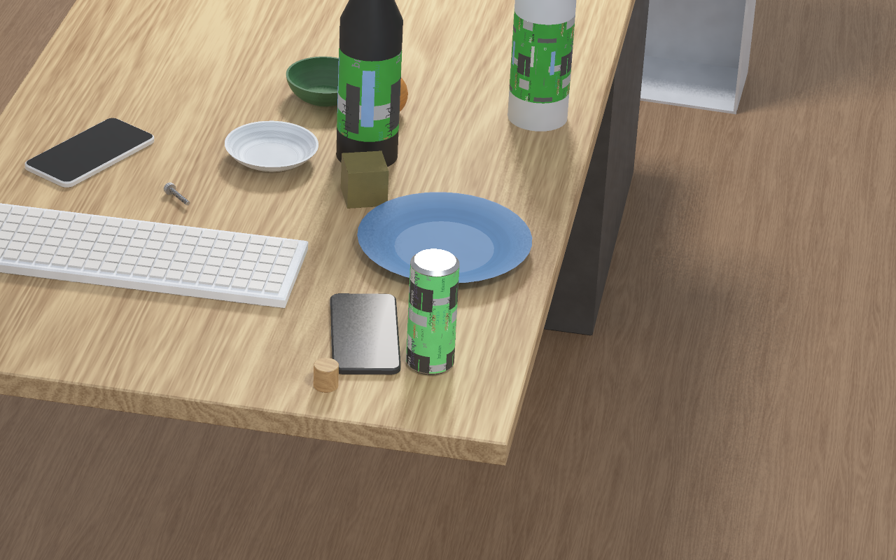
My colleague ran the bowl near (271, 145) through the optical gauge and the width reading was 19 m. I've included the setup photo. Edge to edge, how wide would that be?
19 m can't be right. It looks like about 0.11 m.

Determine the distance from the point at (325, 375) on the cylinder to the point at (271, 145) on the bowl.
0.53 m.

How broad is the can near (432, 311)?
0.05 m.

